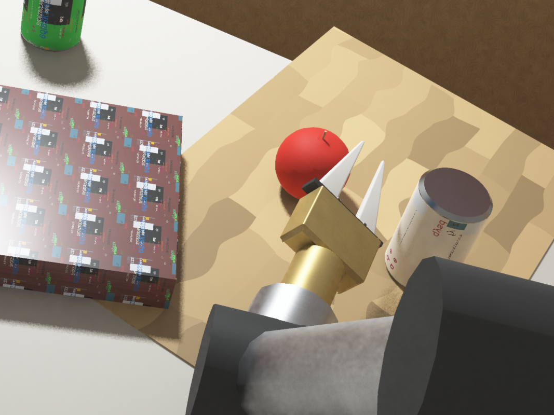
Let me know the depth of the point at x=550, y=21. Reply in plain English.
1508 millimeters or so.
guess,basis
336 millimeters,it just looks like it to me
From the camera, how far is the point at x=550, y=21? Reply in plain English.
It's roughly 1508 millimeters from the lens.
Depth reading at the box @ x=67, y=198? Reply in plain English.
It's about 1000 millimeters away.
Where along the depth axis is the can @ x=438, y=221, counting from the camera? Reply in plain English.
About 1018 millimeters.
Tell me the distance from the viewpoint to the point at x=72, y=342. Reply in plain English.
Depth: 941 millimeters.
